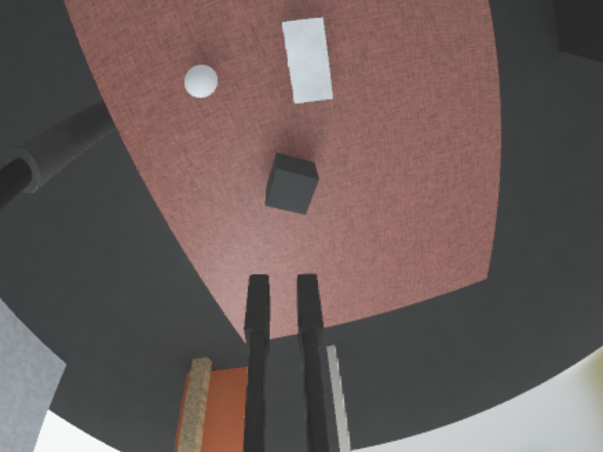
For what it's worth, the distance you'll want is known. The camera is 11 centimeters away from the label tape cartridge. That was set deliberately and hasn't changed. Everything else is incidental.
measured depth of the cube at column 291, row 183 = 39.9 centimeters
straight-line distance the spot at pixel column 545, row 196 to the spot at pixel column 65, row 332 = 326.4 centimeters
